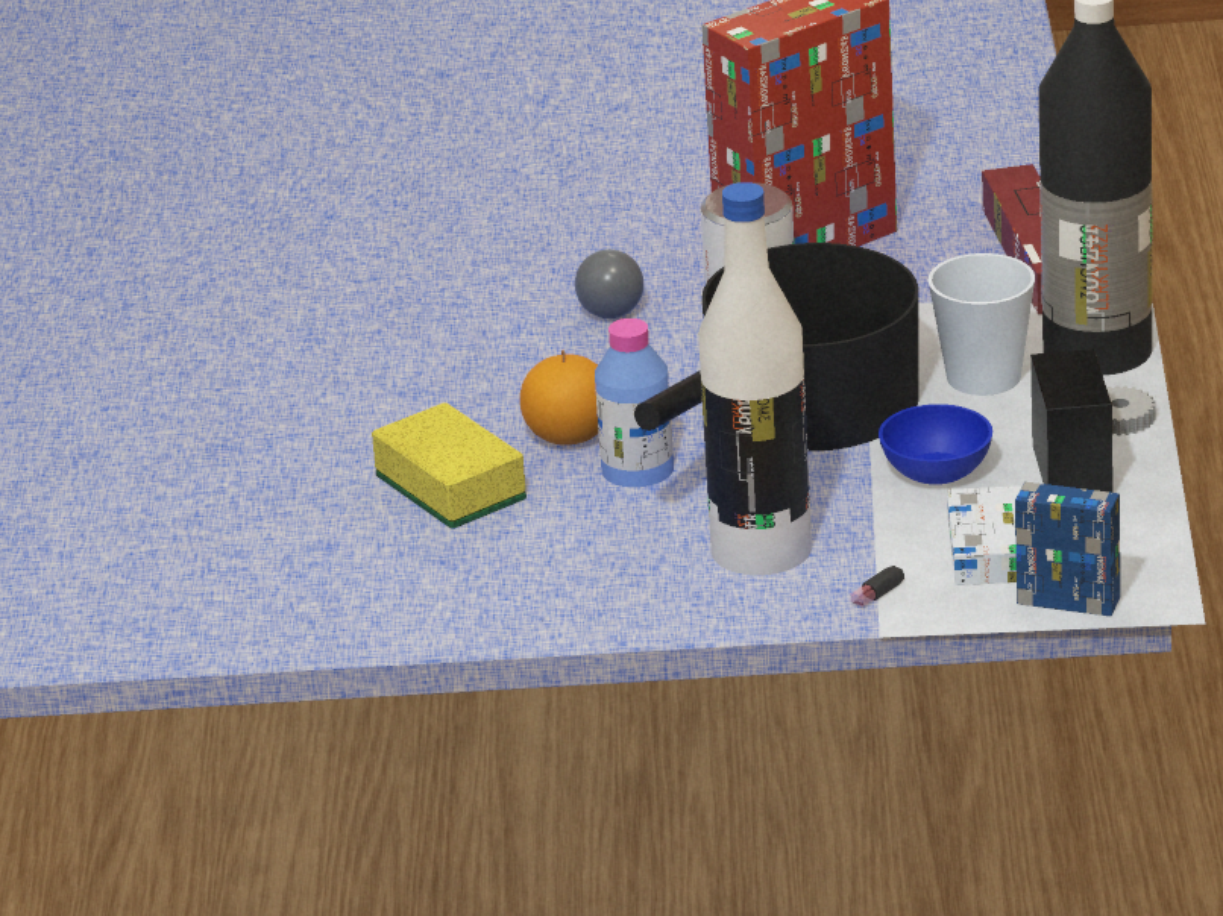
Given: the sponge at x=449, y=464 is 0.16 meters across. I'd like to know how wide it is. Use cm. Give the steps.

Real span = 16.0 cm (your figure)
So the width is 16.0 cm.
